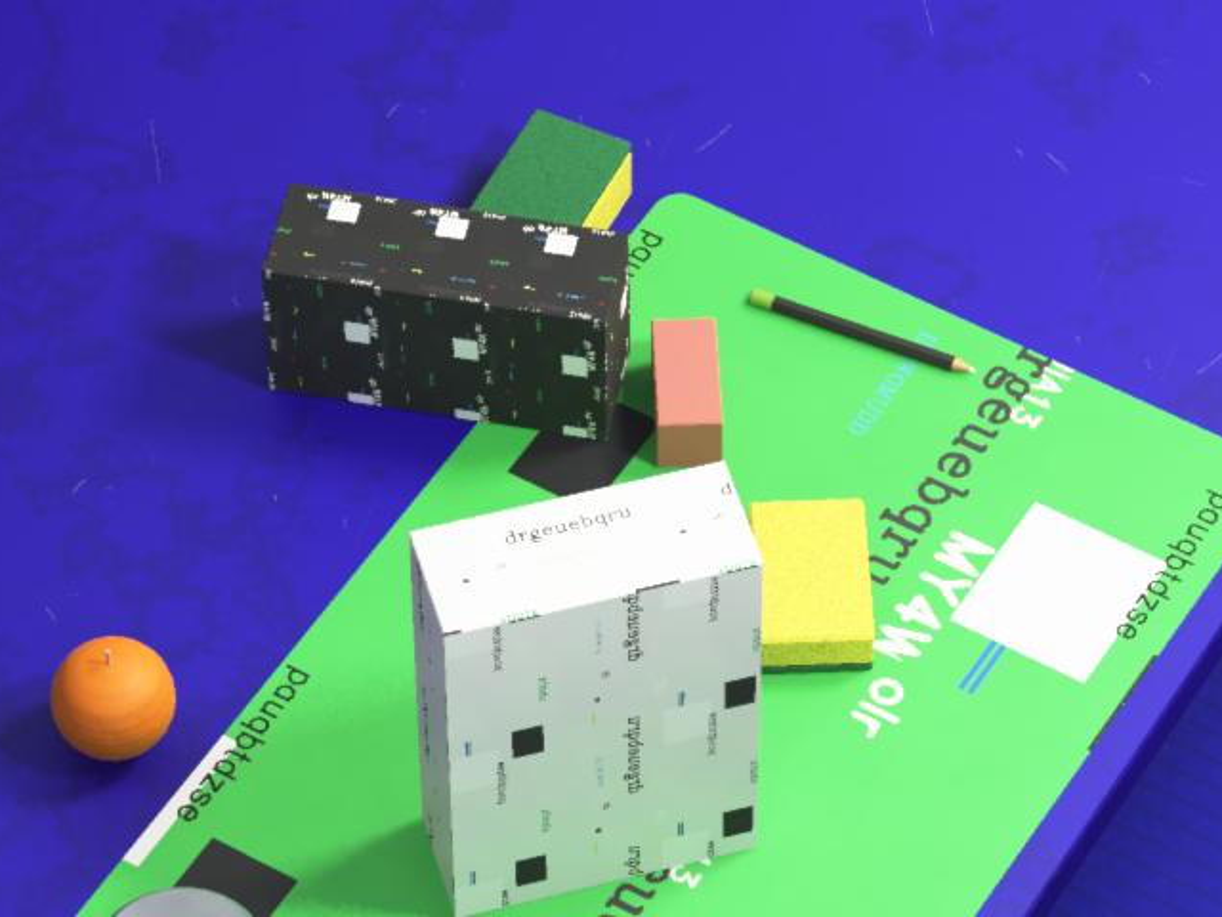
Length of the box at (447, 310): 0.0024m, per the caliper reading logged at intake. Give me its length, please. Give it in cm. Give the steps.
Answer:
0.0024m can't be right, so I'll go by the picture.
Distance ≈ 324.0 cm
Opposite edges: (262, 282), (628, 338)
Apparent size = √((628 − 262)² + (338 − 282)²) = 370 px
Focal length ≈ 6350 px
Actual size = distance × apparent size / focal length = 324.0 × 370 / 6350 = 18.9 cm
